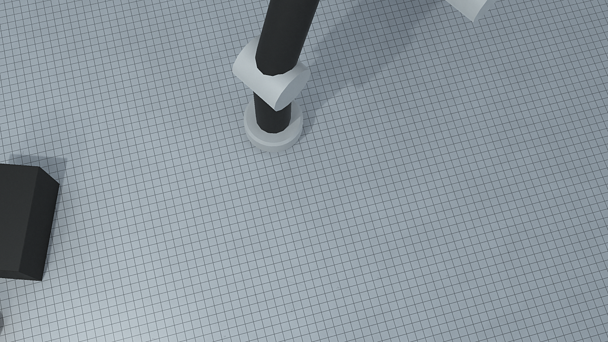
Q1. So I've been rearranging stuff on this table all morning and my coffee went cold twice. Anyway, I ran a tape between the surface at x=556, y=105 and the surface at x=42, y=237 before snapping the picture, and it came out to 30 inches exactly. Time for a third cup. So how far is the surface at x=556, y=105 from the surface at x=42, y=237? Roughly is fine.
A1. 30 inches

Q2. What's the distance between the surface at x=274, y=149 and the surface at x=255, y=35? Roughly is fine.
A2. Roughly 8 inches

